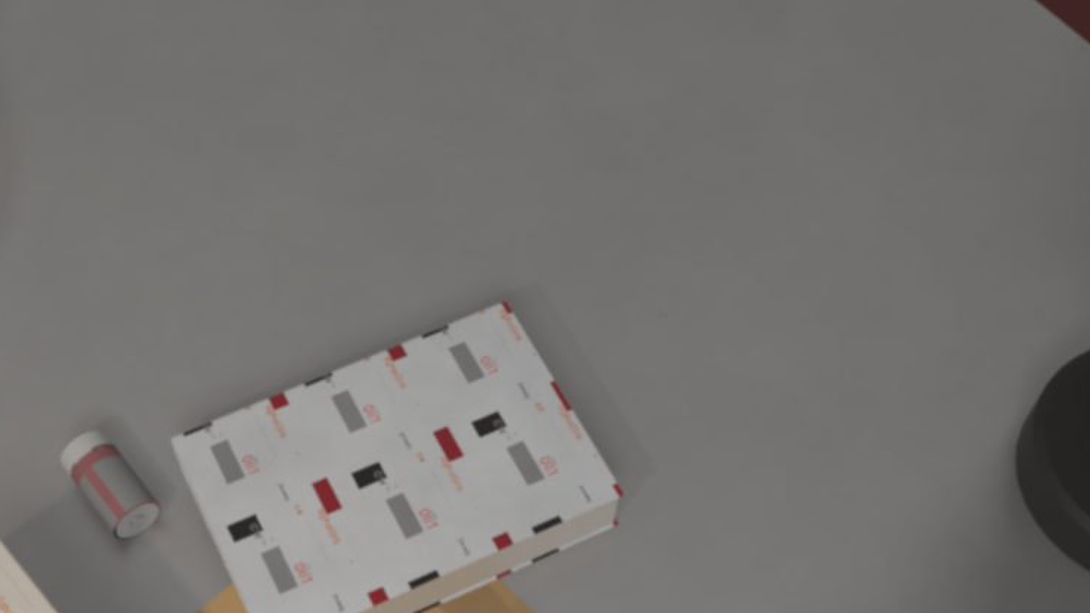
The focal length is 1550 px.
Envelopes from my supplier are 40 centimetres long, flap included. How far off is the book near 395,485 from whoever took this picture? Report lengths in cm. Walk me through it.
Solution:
Real span ≈ 12.6 cm
Endpoints: (350, 366), (454, 597)
Span in the image = √((454 - 350)² + (597 - 366)²) = 253 px
Depth = focal length · real span / span in the image = 1550 · 12.6 / 253 = 77.2 cm
